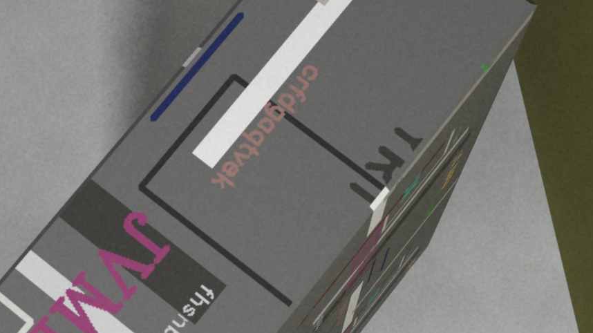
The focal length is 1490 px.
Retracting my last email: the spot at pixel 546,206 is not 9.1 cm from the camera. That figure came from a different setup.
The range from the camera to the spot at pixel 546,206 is 39.3 cm.
